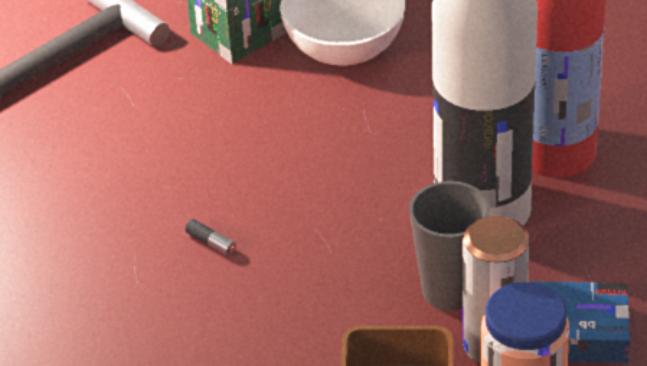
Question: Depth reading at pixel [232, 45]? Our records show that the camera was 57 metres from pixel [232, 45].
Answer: That 57 metres doesn't fit this picture. I'd estimate 2.06 metres.

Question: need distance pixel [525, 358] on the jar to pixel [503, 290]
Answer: About 0.06 metres

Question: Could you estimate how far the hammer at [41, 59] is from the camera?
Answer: About 2.06 metres

